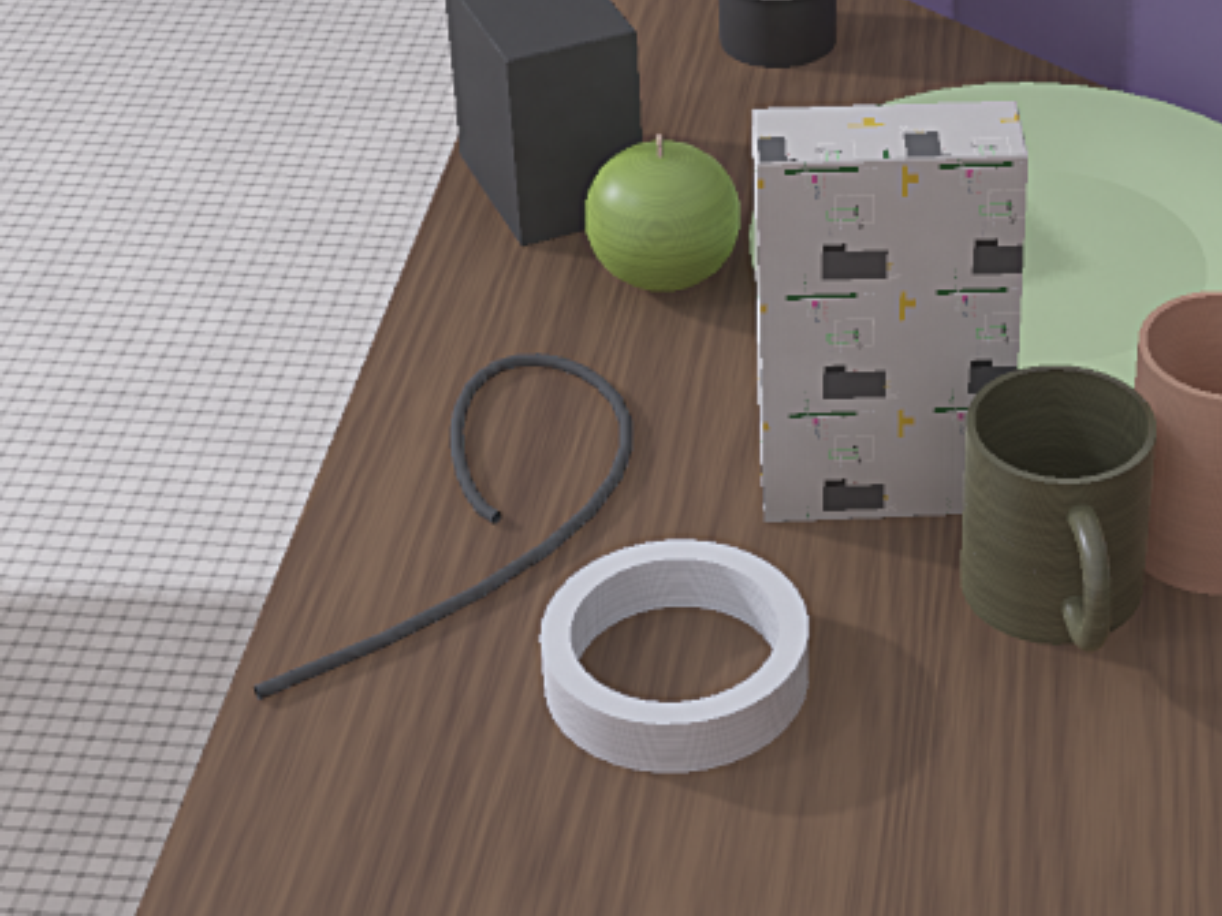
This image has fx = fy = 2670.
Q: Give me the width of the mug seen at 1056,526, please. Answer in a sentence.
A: It measures about 6.8 centimeters.
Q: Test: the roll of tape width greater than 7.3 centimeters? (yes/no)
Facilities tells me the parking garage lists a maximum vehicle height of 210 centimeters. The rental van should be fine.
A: Yes.
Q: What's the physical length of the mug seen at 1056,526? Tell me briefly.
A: close to 10.3 centimeters
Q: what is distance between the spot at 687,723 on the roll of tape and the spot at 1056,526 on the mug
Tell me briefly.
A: Roughly 15.1 centimeters in a straight line.
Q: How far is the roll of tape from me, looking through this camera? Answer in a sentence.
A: The depth is 93.1 centimeters.
